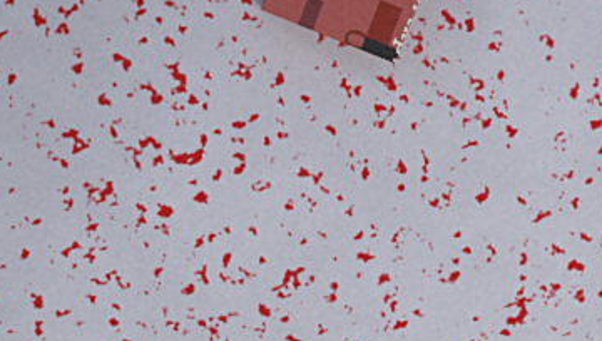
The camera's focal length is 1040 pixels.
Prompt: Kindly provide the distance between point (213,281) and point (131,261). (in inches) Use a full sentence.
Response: A string stretched from point (213,281) to point (131,261) would measure 1.3in.

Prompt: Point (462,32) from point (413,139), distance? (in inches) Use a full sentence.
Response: The direct distance between point (462,32) and point (413,139) works out to 1.9in.

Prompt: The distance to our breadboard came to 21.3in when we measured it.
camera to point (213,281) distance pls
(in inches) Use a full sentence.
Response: Point (213,281) sits 16.8in from the camera.

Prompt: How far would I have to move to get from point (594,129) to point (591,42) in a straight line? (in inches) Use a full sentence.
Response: The direct distance between point (594,129) and point (591,42) works out to 1.4in.

